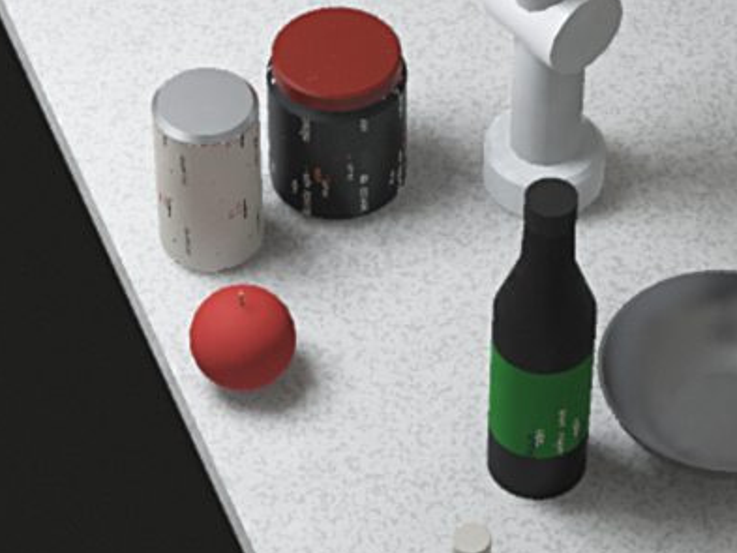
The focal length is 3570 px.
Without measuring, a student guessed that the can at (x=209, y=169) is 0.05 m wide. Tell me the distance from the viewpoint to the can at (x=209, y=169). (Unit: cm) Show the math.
Actual size ≈ 6.4 cm
Opposite edges: (156, 171), (261, 167)
Size in pixels = √((261 - 156)² + (171 - 167)²) = 105 px
Depth = focal length · actual size / size in pixels = 3570 · 6.4 / 105 = 217.6 cm
